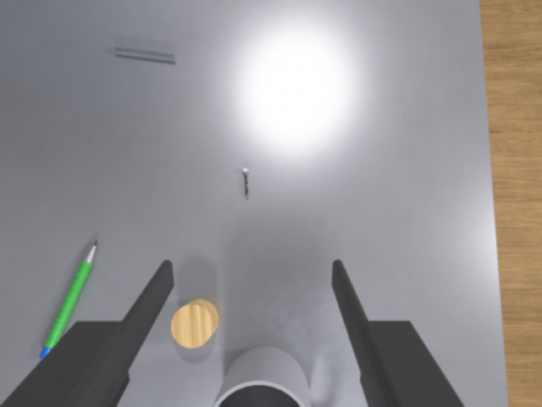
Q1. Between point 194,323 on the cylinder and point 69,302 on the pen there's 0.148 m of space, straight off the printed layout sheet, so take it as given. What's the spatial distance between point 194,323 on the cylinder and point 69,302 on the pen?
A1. Straight line: 0.148 m.

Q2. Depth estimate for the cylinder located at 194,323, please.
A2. Depth: 0.342 m.

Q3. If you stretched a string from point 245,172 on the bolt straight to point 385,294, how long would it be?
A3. It comes to 0.207 m.

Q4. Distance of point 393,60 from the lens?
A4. Depth: 0.402 m.

